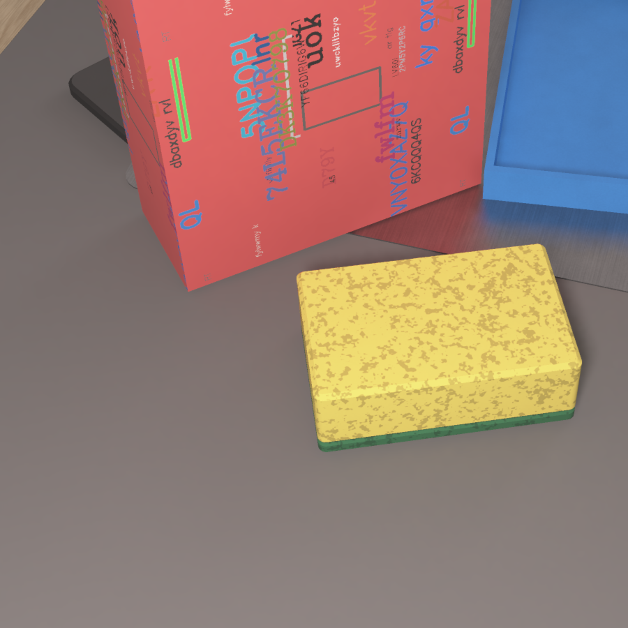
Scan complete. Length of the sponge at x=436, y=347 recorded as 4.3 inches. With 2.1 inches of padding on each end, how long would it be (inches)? 8.5 inches.
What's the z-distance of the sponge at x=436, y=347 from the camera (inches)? 20.8 inches.
